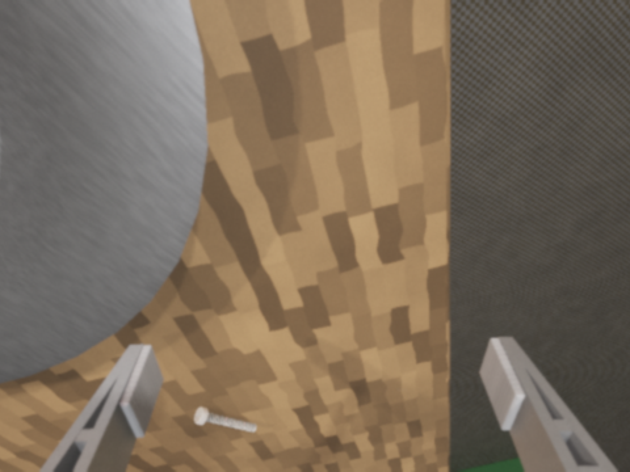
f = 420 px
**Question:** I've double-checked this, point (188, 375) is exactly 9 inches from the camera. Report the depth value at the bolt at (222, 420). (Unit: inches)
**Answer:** 10 inches.

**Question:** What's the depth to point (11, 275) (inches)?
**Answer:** 6 inches.

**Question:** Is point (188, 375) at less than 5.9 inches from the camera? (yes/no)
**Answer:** No.

